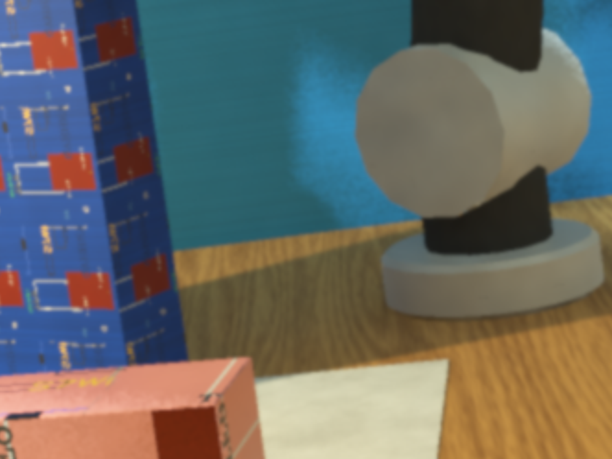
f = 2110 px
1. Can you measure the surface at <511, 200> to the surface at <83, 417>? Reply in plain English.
Estimated: 501 millimetres.
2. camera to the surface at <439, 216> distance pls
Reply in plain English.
About 1277 millimetres.
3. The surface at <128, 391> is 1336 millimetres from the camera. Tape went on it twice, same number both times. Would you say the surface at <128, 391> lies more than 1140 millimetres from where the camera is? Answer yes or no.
Yes.
